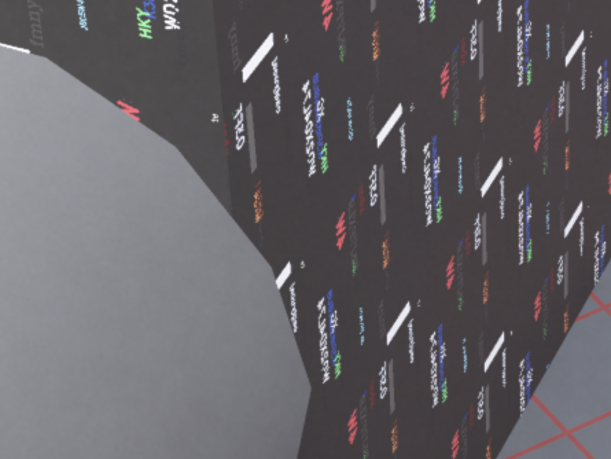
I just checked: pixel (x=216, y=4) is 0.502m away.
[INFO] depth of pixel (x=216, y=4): 0.502m.
